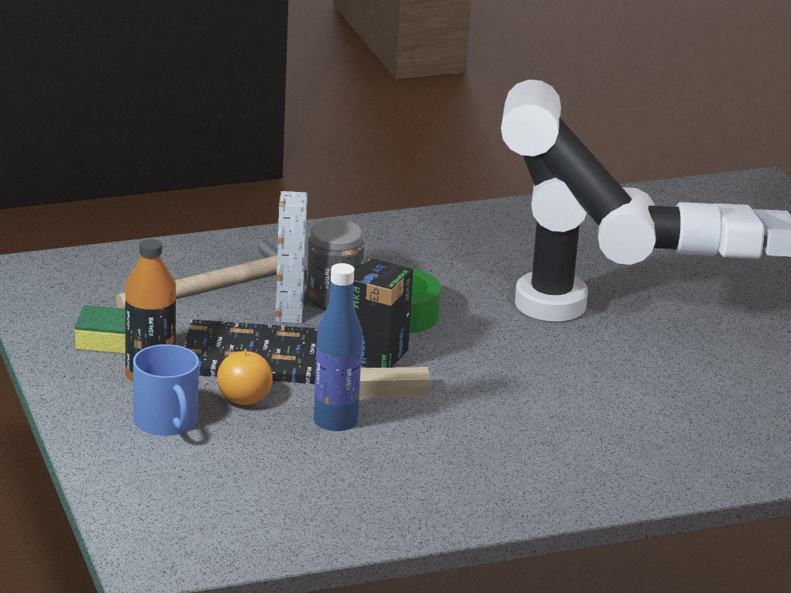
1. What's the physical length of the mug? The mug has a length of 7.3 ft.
I think there's been a mix-up: it looks like 0.4 ft, not 7.3 ft.
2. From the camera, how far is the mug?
10.6 ft
